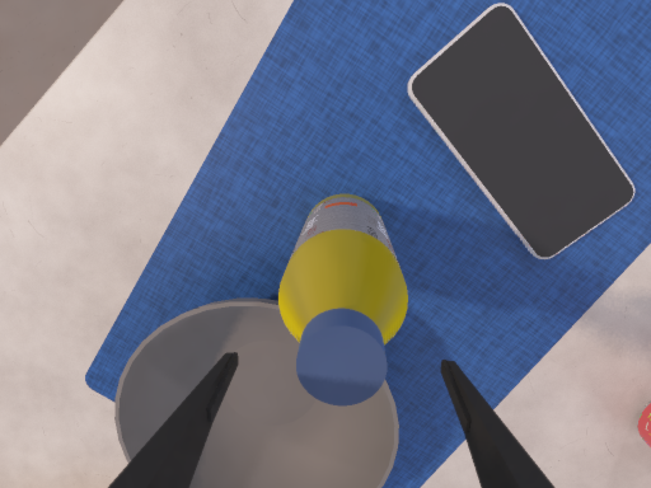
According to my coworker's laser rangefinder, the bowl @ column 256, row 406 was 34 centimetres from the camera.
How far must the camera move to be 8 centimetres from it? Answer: 26 centimetres
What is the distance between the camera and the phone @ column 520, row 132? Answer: 26.7 centimetres
